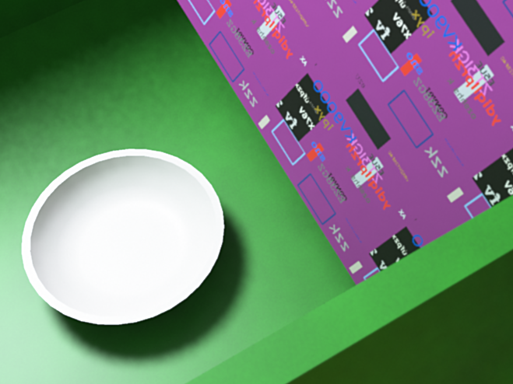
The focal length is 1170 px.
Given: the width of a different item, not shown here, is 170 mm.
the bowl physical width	79 mm.
